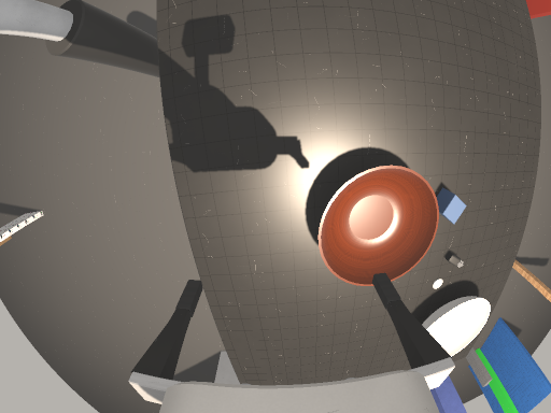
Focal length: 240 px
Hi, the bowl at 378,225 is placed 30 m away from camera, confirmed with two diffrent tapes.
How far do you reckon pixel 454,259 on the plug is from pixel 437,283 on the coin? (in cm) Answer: 5.6 cm
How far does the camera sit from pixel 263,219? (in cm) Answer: 29.9 cm
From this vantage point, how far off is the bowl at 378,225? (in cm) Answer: That 30 m doesn't fit this picture. I'd estimate 29.6 cm.
